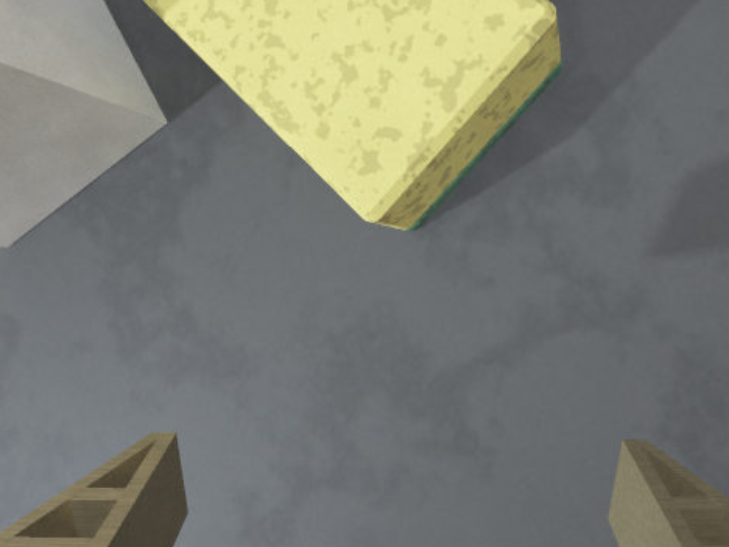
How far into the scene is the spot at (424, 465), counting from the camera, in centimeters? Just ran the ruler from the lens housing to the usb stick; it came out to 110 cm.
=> approximately 15.6 centimetres
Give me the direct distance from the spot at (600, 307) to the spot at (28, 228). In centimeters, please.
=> approximately 17.4 centimetres
